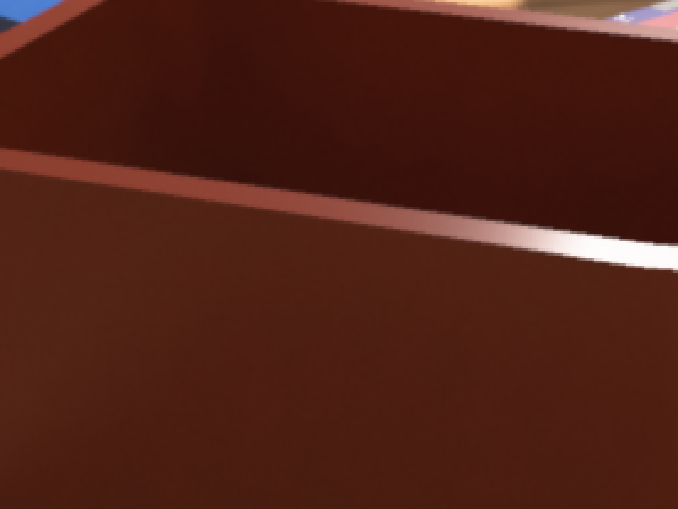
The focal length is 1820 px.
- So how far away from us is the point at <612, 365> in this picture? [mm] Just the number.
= 186
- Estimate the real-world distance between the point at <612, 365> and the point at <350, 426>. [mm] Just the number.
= 32
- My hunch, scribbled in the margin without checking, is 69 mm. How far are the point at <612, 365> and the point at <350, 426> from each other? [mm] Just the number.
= 32
